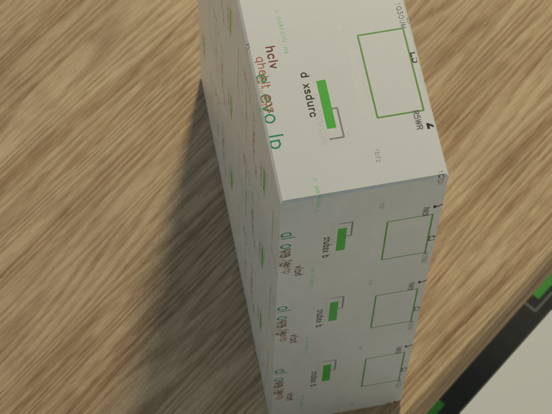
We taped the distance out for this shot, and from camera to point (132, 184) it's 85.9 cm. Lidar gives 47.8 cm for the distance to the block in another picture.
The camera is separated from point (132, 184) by 85.9 cm.
